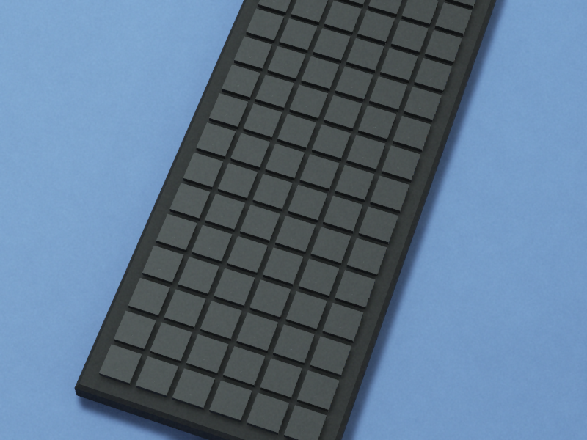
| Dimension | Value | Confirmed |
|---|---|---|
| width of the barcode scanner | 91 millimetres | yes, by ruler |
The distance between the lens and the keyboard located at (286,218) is 839 millimetres.
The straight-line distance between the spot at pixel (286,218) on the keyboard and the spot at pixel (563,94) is 173 millimetres.
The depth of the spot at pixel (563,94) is 893 millimetres.
